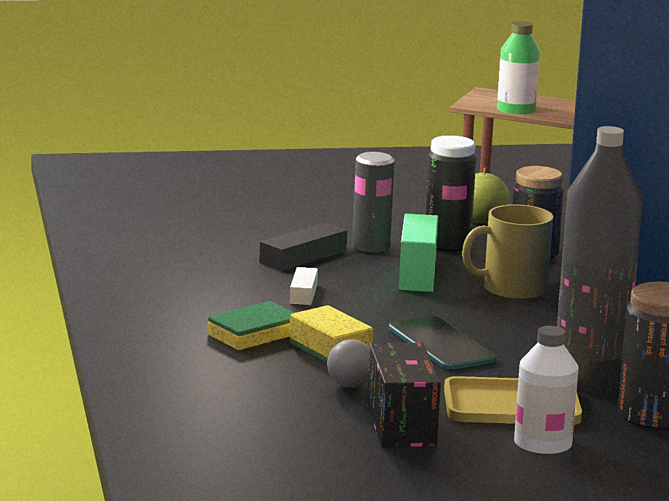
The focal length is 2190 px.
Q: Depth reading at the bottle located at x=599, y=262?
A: Approx. 8.3 ft.
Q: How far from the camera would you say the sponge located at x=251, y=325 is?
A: Approx. 8.8 ft.
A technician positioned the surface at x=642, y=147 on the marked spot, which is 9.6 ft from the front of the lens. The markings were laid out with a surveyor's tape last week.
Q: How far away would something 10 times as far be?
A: 96 ft.
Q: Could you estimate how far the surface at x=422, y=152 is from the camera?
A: Approx. 12.6 ft.
